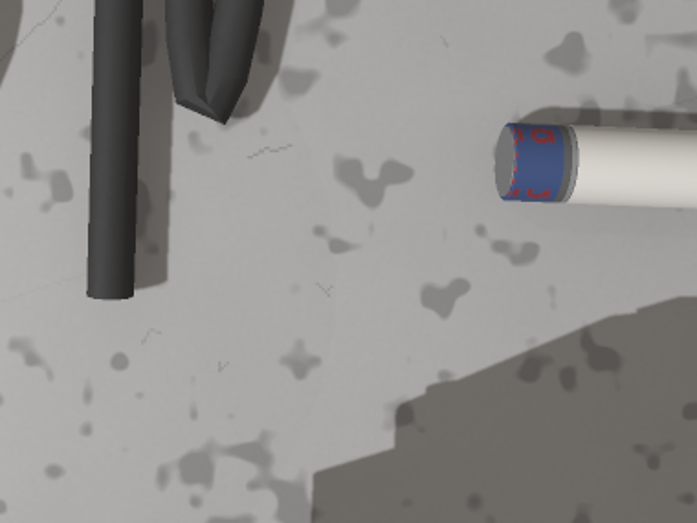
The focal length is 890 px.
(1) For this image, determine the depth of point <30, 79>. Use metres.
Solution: 0.119 m
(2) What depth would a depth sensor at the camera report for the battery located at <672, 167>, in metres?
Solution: 0.118 m
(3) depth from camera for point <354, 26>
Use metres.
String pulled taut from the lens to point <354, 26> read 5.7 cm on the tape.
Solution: 0.057 m
